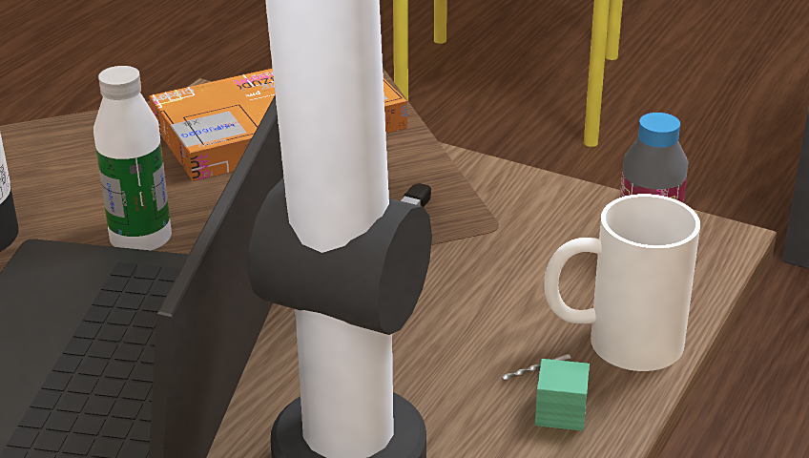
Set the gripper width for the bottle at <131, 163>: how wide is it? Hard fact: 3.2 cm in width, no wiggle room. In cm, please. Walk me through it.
Actual span ≈ 3.2 cm (from the question)
No estimate is needed, so the answer is 3.2 cm.
